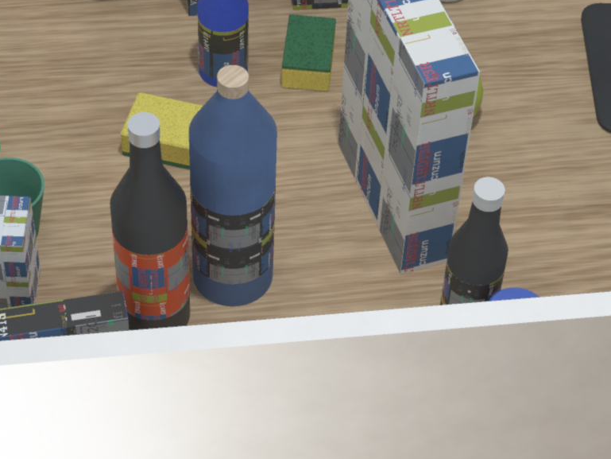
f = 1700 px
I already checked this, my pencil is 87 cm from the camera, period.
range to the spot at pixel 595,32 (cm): 211
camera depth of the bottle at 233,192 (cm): 169
